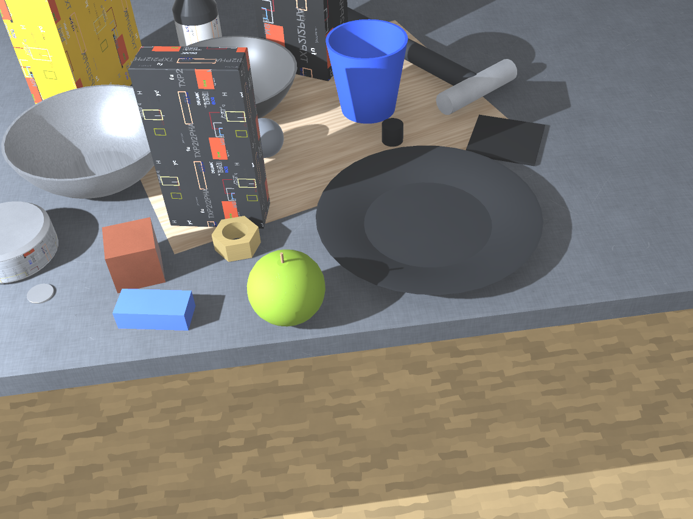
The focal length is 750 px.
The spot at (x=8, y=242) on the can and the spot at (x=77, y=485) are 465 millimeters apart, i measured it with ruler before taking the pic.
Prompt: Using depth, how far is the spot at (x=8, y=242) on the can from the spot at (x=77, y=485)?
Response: 465 millimeters

